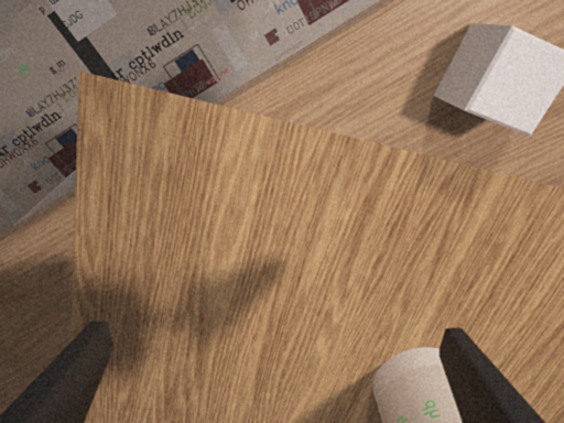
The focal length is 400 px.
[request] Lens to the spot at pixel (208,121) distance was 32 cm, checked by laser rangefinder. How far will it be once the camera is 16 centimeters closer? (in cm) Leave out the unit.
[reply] 16
